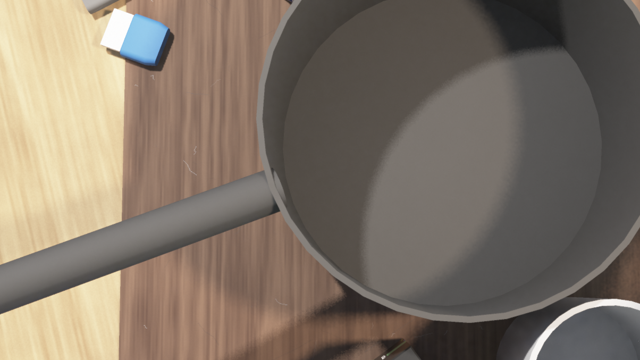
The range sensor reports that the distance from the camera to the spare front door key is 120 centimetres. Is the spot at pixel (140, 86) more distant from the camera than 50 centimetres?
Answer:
Yes.
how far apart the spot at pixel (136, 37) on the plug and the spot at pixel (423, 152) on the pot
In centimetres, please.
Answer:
18 centimetres.
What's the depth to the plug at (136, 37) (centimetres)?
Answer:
61 centimetres.
